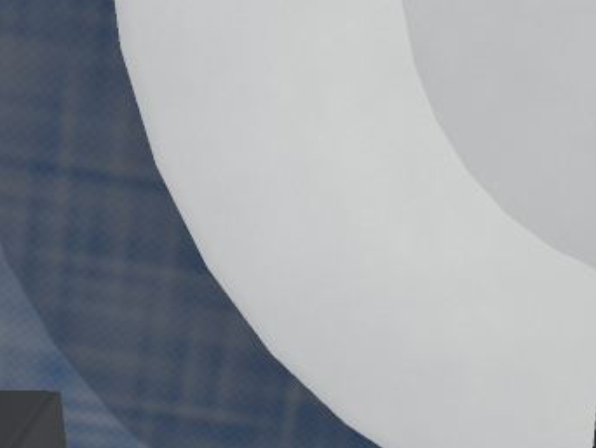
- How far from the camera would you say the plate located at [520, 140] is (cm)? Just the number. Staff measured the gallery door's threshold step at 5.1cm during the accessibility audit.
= 17.8
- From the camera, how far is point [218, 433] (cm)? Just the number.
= 19.9
